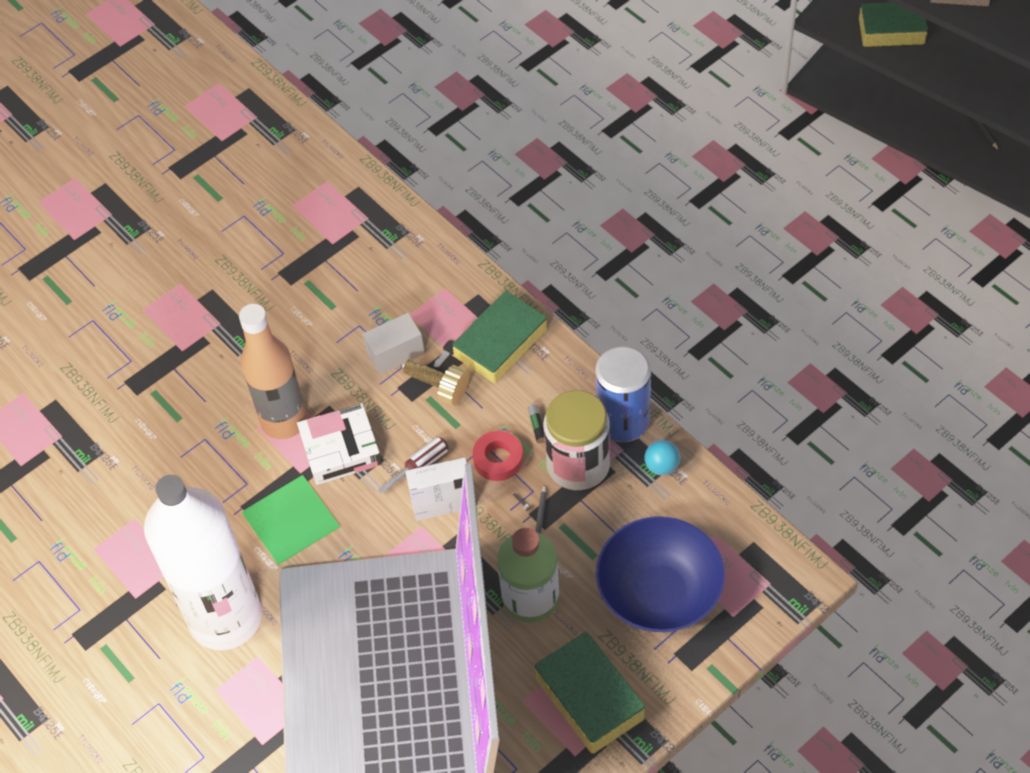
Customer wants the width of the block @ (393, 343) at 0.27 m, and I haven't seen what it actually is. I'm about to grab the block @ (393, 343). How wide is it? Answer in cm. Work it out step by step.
Distance ≈ 228.2 cm
Endpoints: (368, 355), (419, 331)
Apparent size = √((419 − 368)² + (355 − 331)²) = 56 px
Focal length ≈ 1800 px
Real size = distance × apparent size ÷ focal length = 228.2 × 56 ÷ 1800 = 7.1 cm
